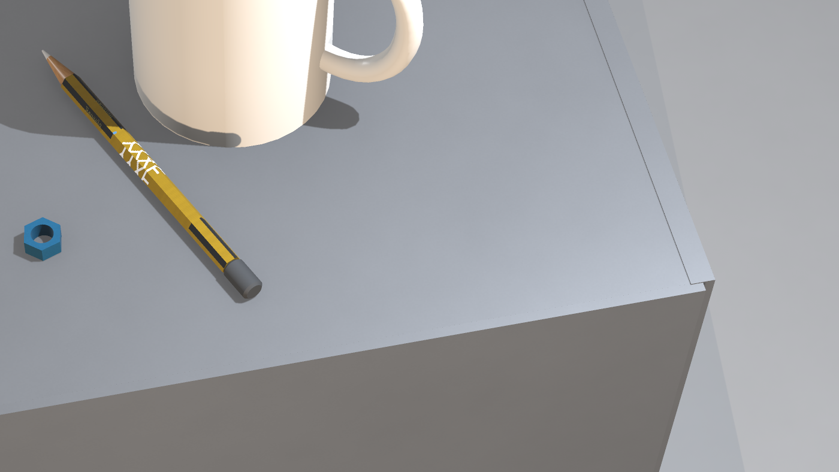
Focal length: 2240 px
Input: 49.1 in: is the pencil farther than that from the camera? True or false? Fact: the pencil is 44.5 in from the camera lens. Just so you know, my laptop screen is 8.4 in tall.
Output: False.
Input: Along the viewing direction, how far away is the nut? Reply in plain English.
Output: Depth: 44 in.
